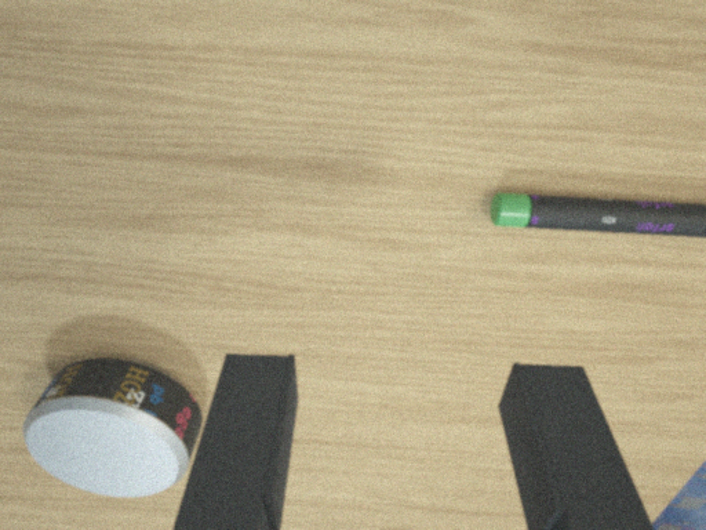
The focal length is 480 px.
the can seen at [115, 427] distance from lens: 23.5 cm.
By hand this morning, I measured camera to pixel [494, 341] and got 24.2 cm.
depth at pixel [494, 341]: 24.2 cm.
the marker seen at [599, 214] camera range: 18.5 cm.
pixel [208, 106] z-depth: 17.8 cm.
